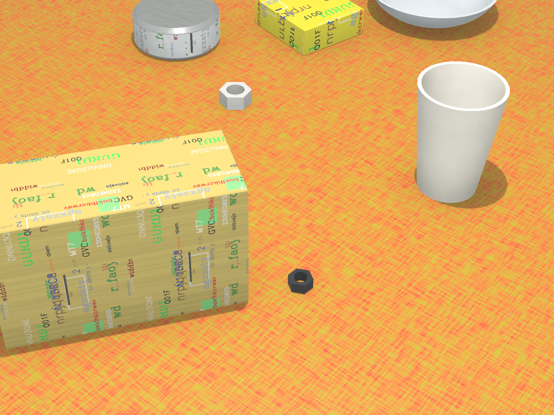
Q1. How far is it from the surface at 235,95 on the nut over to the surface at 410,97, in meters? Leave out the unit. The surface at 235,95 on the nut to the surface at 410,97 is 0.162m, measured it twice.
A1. 0.162

